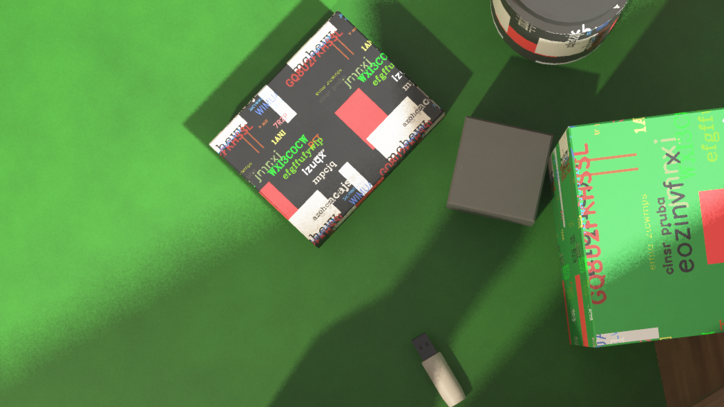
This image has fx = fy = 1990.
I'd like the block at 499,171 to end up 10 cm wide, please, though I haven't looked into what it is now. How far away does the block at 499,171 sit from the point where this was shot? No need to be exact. 95 cm
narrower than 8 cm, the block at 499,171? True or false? true
